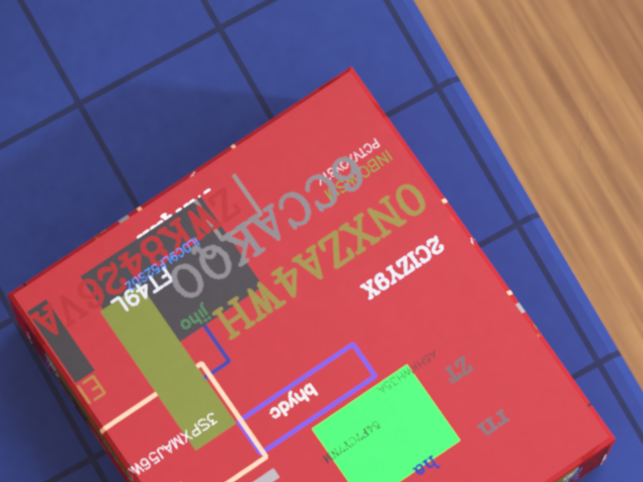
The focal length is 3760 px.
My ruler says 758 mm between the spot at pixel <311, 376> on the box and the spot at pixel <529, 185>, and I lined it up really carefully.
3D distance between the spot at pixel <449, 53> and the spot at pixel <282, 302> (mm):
767
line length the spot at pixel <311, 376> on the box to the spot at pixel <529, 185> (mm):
758
